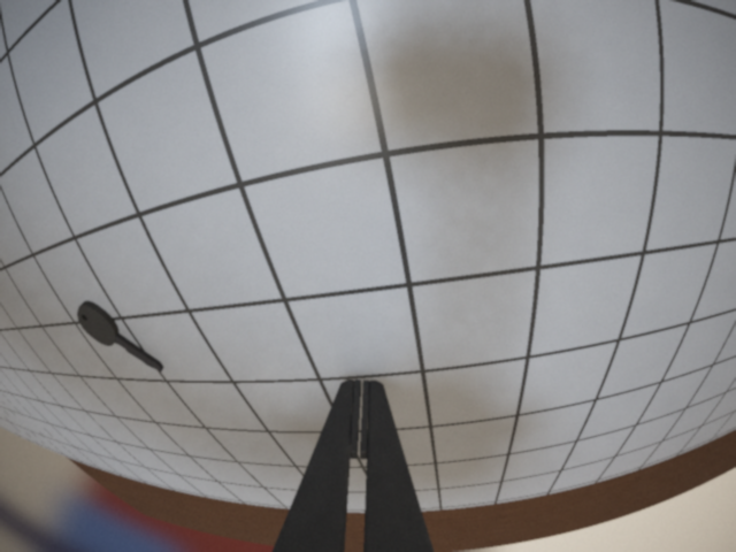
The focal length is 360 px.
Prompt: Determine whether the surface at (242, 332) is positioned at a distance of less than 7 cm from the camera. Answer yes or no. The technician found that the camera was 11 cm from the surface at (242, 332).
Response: no

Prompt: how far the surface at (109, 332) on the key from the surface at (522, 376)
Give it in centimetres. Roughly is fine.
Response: 16 cm

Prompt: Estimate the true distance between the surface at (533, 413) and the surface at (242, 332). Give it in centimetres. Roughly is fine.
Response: 12 cm

